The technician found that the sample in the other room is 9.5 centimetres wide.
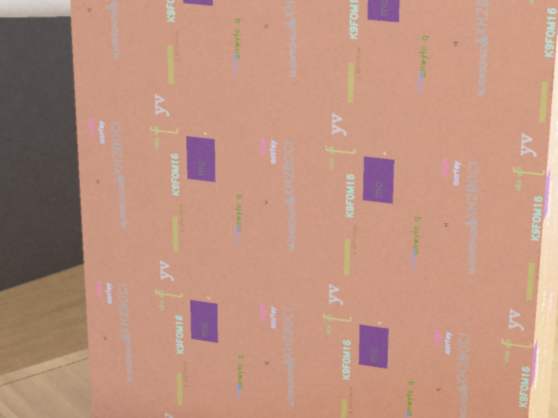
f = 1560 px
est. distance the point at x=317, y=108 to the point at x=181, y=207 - 6.5 centimetres.
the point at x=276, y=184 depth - 53.2 centimetres.
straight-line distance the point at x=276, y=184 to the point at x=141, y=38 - 6.8 centimetres.
